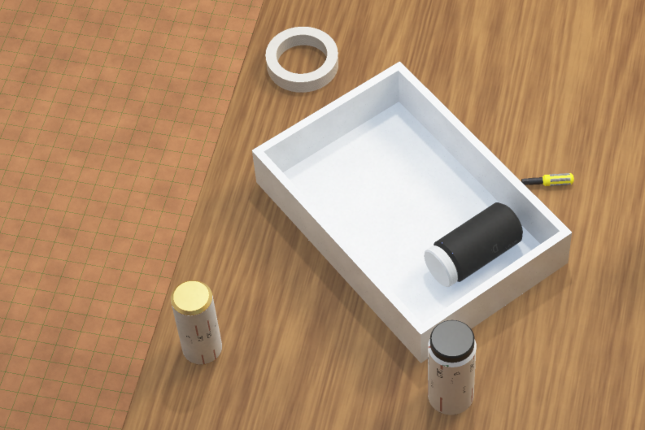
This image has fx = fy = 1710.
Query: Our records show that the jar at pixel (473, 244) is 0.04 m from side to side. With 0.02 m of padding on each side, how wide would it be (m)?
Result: 0.08
